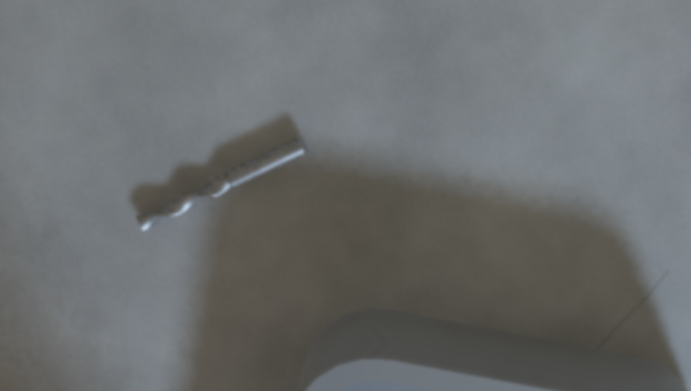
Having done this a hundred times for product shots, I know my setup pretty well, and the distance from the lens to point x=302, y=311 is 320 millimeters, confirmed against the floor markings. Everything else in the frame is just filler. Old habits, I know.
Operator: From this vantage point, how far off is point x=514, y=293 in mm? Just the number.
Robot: 313
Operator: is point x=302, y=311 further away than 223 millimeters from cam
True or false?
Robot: true
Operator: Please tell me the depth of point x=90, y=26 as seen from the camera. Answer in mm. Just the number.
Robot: 295
